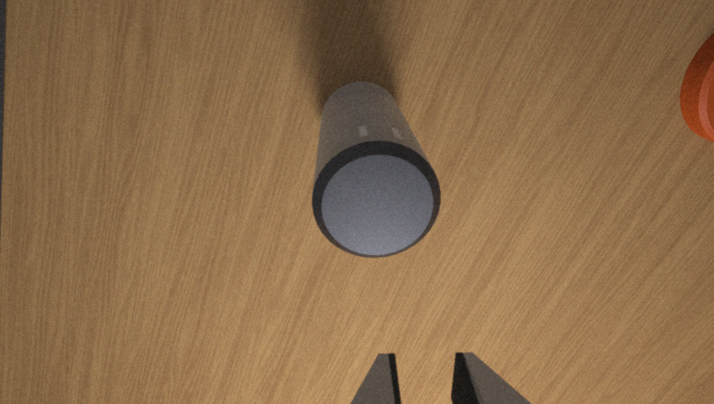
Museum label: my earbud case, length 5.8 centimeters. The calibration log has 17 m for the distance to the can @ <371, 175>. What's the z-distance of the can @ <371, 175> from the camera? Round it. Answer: I think there's been a mix-up: it looks like 17 centimeters, not 17 m.
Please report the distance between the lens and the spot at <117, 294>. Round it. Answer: Roughly 35 centimeters.
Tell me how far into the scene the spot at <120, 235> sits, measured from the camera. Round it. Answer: Roughly 33 centimeters.
